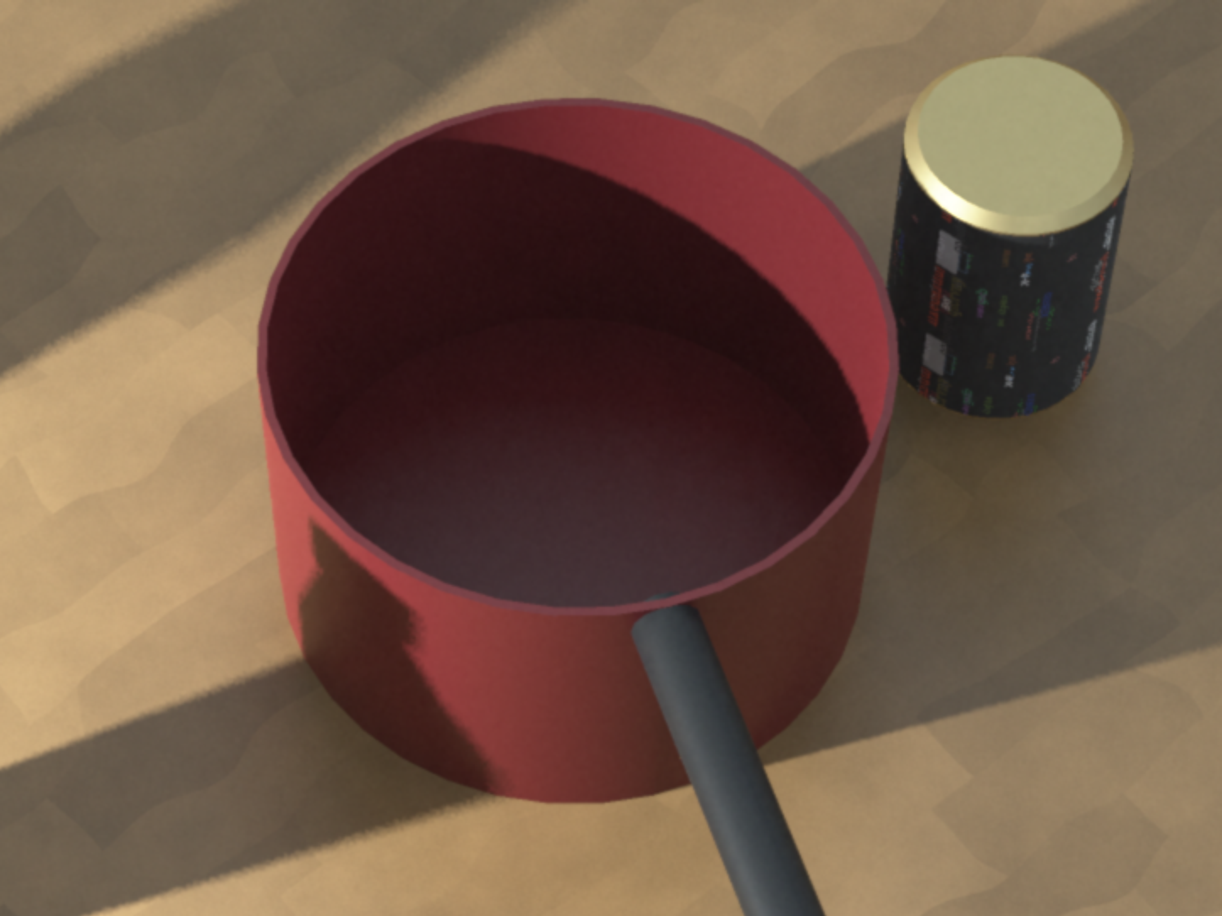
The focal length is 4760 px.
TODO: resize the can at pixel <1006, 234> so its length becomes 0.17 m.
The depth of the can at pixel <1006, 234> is 1.52 m.
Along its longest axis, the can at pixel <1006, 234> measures 0.13 m.
